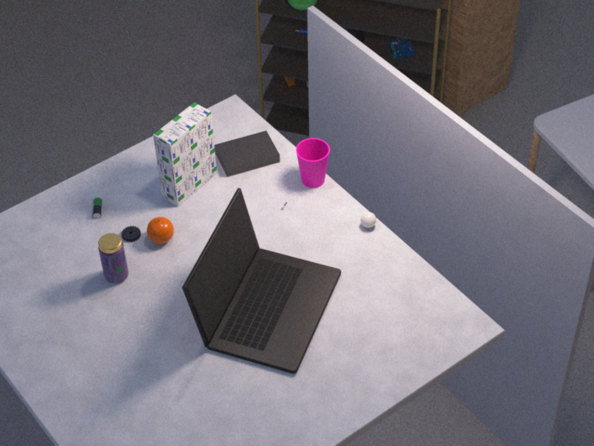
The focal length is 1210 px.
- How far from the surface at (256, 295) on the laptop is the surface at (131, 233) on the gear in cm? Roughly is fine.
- 39 cm
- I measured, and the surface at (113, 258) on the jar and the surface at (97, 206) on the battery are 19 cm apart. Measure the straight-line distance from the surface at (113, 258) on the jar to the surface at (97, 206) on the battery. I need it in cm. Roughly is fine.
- 19 cm
